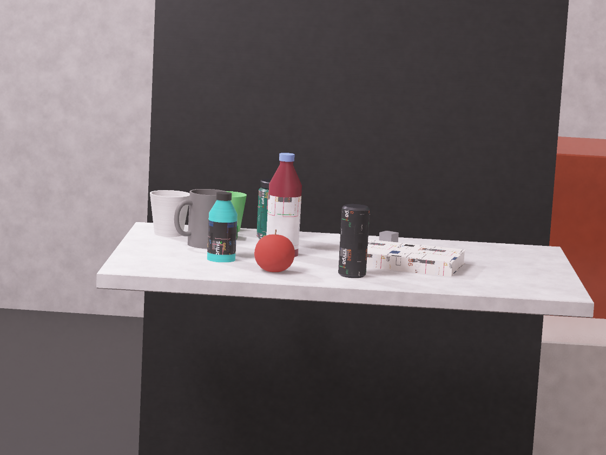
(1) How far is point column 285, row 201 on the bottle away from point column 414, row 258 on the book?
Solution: The Euclidean distance from point column 285, row 201 on the bottle to point column 414, row 258 on the book measures 0.28 metres.
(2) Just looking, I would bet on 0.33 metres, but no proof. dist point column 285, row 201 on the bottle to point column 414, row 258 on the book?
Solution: Measured point to point, point column 285, row 201 on the bottle and point column 414, row 258 on the book are 0.28 metres apart.
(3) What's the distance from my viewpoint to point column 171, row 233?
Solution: Along the camera's viewing axis, point column 171, row 233 is 3.48 metres out.
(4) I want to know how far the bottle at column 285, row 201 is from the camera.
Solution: Measured from the camera, the bottle at column 285, row 201 is 3.31 metres away.
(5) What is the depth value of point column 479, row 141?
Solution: Point column 479, row 141 sits 3.86 metres from the camera.
